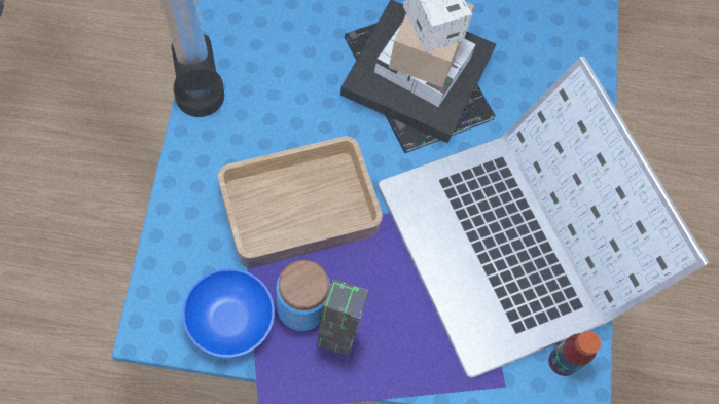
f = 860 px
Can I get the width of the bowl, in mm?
128

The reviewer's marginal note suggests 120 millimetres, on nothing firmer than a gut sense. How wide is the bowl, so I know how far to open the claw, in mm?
128

